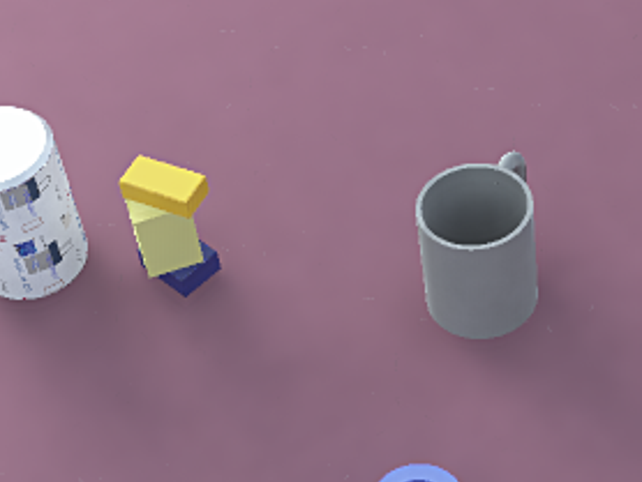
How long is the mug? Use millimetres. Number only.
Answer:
105
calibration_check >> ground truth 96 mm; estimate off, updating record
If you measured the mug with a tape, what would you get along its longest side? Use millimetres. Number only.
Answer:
96
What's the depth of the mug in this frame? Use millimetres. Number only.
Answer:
1046
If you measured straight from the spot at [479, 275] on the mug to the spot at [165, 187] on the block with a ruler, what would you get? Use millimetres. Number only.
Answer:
183
